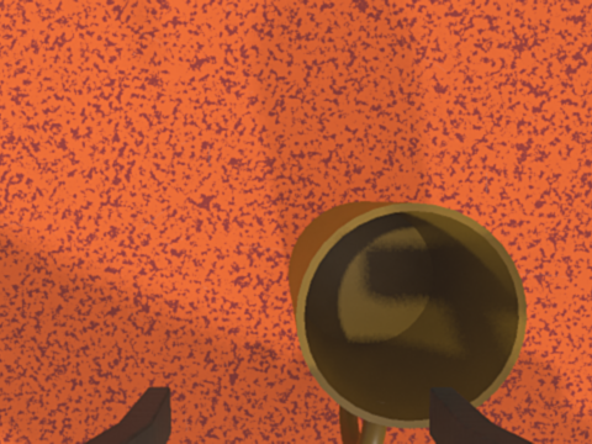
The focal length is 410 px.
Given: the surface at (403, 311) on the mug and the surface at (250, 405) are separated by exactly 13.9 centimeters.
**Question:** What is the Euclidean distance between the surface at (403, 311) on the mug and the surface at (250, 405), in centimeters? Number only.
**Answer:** 13.9

